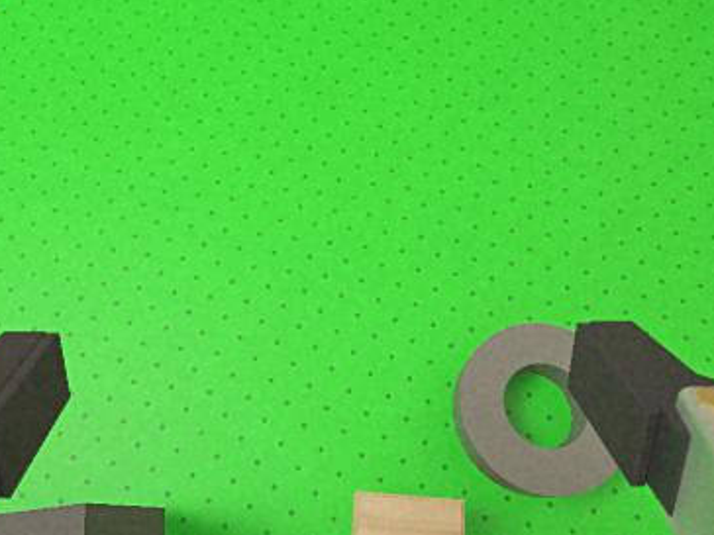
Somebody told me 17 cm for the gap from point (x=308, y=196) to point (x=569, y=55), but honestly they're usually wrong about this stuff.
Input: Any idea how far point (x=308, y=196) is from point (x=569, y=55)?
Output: 15.8 cm
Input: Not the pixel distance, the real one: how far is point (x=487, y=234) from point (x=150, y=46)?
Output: 20.2 cm
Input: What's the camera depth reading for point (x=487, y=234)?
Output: 29.7 cm
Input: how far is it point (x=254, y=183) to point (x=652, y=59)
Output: 21.6 cm
